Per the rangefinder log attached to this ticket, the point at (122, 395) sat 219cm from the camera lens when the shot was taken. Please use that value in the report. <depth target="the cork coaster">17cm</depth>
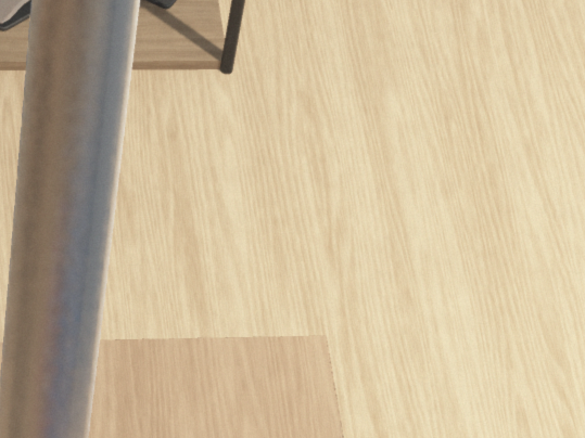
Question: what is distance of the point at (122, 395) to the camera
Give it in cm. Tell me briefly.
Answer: Seen from the camera, the point at (122, 395) lies at a depth of 219cm.

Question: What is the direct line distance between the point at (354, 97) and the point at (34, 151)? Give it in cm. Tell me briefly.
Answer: Going straight from the point at (354, 97) to the point at (34, 151) covers 202cm.

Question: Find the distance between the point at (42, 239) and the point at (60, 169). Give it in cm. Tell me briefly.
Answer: Measured point to point, the point at (42, 239) and the point at (60, 169) are 6cm apart.

